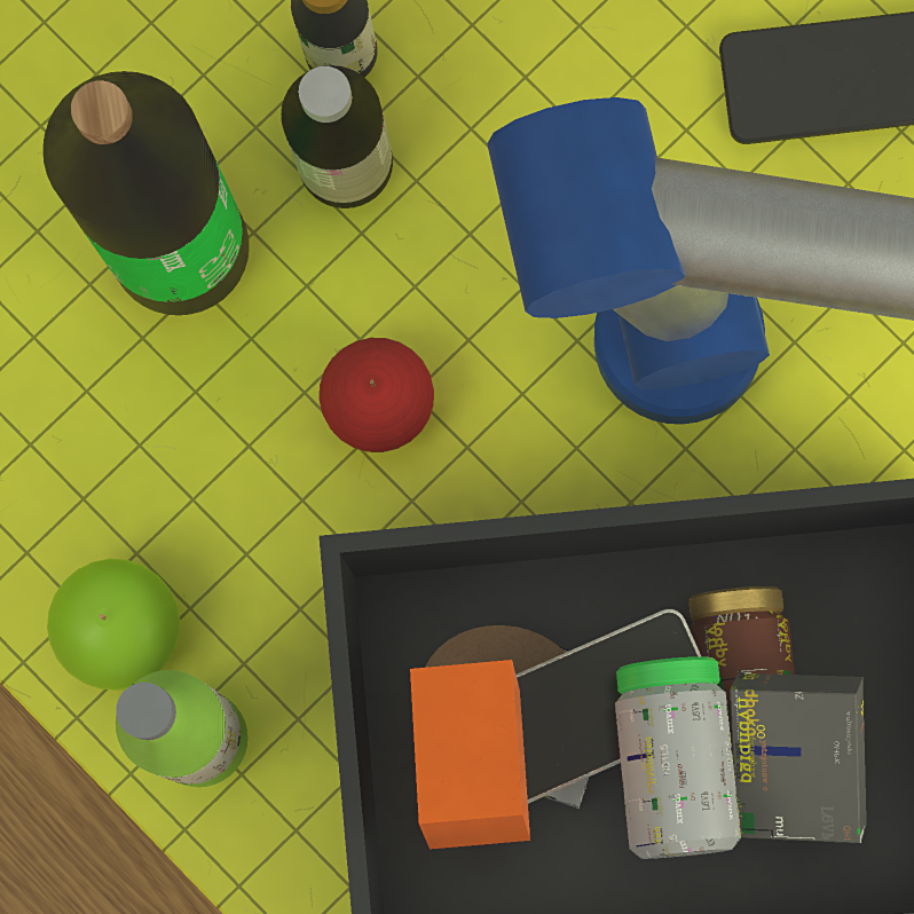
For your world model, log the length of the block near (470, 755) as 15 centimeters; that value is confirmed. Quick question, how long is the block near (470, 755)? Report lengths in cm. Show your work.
True size = 15.0 cm (from the question)
No estimate is needed, so the answer is 15.0 cm.
